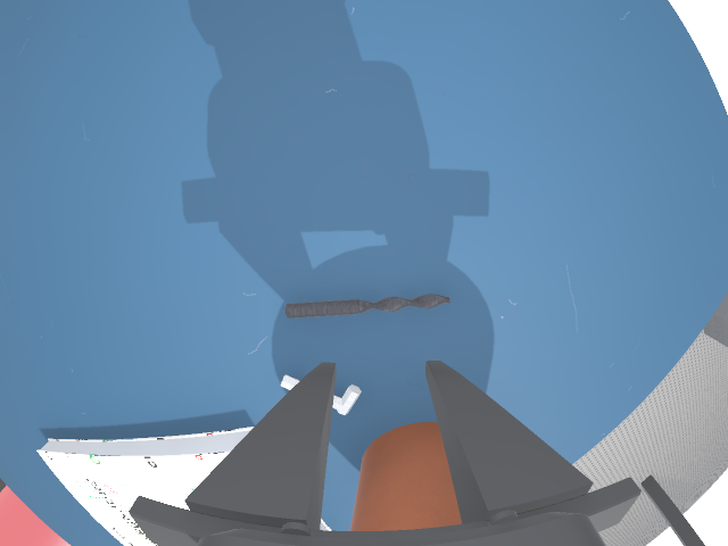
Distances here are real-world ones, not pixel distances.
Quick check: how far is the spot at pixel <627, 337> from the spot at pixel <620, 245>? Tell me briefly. About 0.055 meters, straight-line.
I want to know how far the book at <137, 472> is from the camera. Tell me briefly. About 0.139 meters.
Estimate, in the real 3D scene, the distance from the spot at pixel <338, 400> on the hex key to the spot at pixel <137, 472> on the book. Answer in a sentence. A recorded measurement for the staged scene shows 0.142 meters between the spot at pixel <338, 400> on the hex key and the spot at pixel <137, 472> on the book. It comes to 0.142 meters.
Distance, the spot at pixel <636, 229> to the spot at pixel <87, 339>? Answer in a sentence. It comes to 0.295 meters.
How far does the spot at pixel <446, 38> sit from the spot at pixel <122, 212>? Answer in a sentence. It comes to 0.155 meters.
